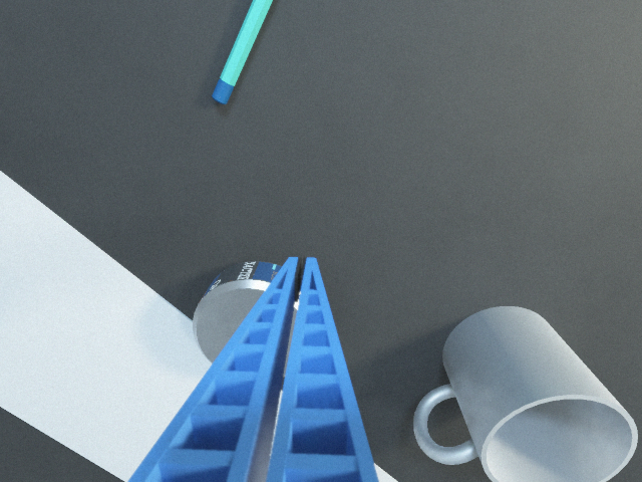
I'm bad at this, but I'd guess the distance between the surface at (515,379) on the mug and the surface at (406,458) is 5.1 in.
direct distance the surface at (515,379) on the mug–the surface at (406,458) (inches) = 7
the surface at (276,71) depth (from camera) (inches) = 8.5
